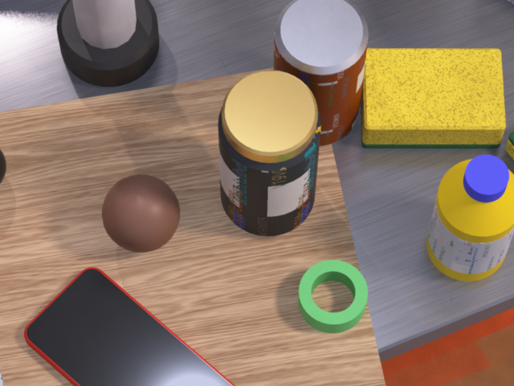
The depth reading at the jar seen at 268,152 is 1.17m.
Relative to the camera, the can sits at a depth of 1.218m.
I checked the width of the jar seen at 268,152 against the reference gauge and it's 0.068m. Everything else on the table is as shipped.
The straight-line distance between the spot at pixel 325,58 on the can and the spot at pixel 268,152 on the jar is 0.091m.
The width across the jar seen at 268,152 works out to 0.068m.
